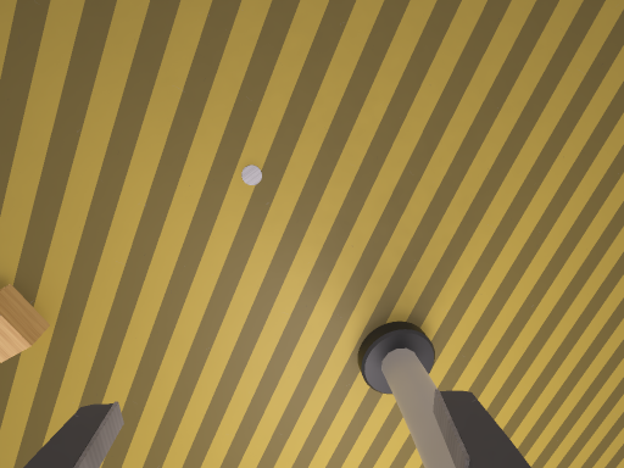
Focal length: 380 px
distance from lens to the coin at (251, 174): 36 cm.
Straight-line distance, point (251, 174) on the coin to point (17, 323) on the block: 25 cm.
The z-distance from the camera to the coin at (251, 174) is 36 cm.
